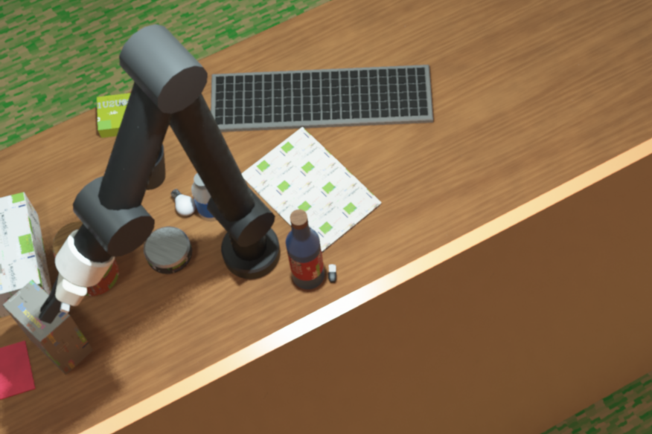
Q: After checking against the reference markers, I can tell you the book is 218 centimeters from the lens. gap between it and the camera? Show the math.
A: Depth ≈ 218.0 cm, as given
So the depth is 218.0 cm.
